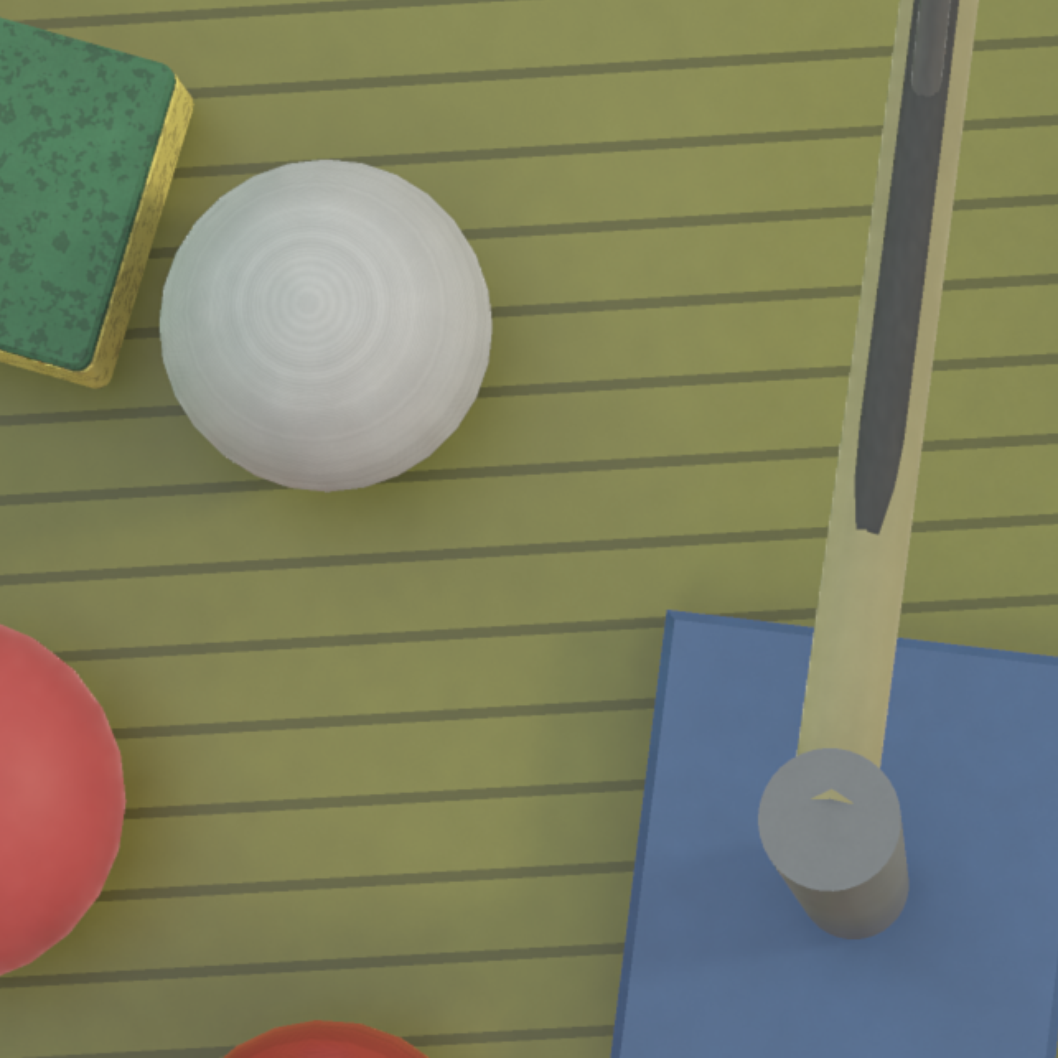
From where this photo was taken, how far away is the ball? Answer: 1.129 metres
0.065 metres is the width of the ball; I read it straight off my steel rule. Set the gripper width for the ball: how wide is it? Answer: 0.065 metres
